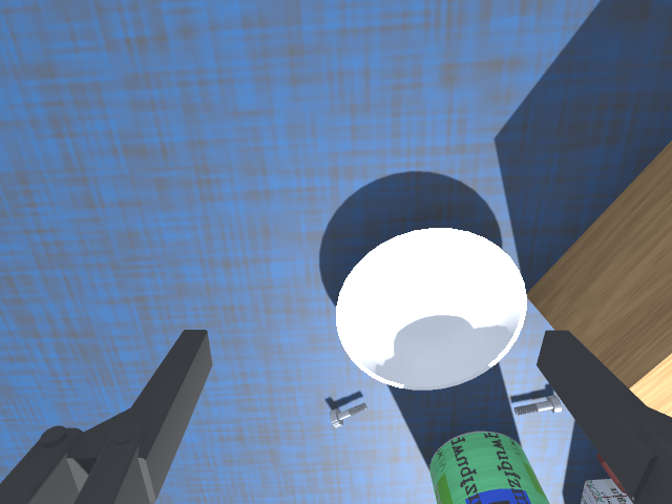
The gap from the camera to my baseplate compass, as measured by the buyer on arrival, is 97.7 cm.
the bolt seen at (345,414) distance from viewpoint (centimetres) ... 28.7
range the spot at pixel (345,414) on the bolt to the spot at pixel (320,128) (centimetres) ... 19.7
